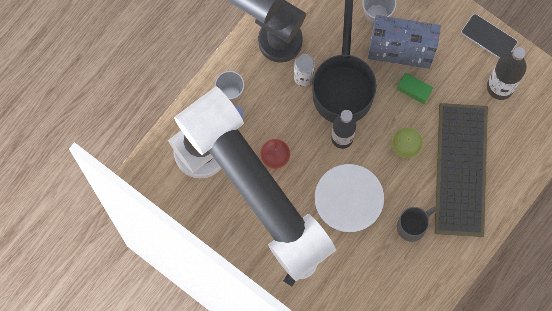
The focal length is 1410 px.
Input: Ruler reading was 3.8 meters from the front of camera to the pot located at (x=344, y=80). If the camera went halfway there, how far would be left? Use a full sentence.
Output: That would be 1.9 meters.
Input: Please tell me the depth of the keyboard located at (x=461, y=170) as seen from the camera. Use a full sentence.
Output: The range from the camera to the keyboard located at (x=461, y=170) is 3.73 meters.
